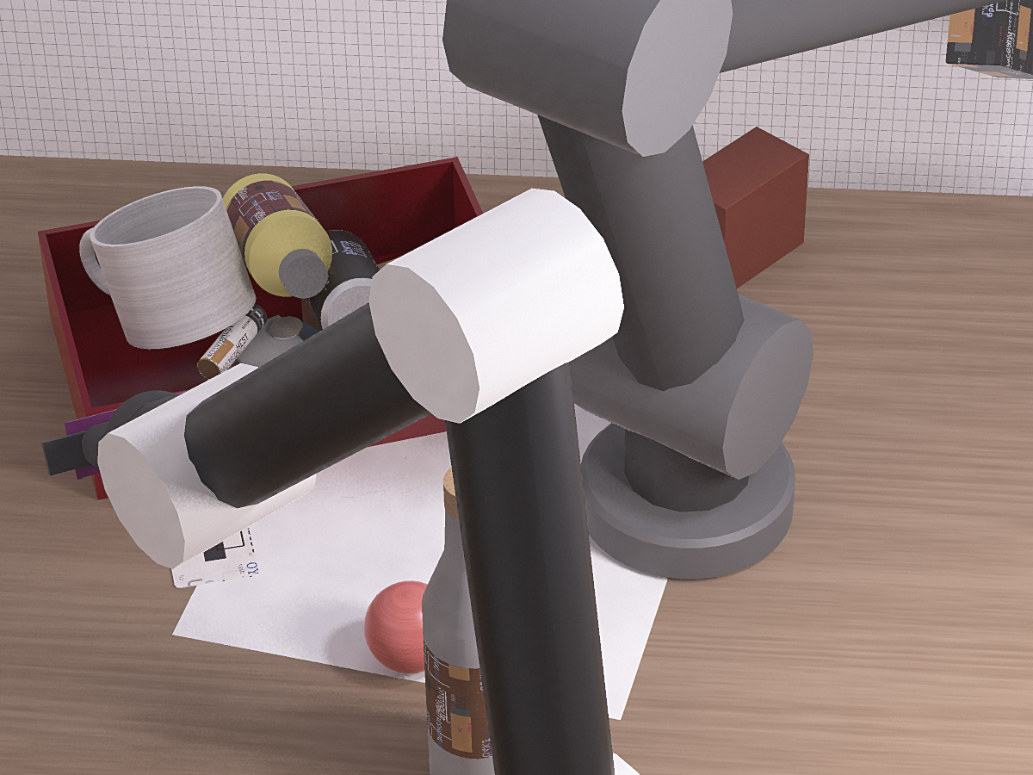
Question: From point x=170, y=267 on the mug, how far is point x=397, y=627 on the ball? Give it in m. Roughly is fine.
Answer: 0.3

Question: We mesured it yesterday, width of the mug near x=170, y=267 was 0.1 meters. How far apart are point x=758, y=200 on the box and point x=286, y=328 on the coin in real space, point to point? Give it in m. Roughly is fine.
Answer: 0.4

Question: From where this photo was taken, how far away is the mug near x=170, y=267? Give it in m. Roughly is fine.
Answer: 2.1

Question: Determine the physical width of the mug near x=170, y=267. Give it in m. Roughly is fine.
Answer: 0.1

